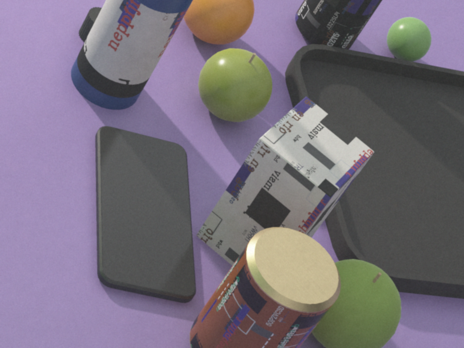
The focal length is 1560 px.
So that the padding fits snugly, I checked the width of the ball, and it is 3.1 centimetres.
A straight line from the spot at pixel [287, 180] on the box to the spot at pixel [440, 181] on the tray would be 21 centimetres long.
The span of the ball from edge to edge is 3.1 centimetres.
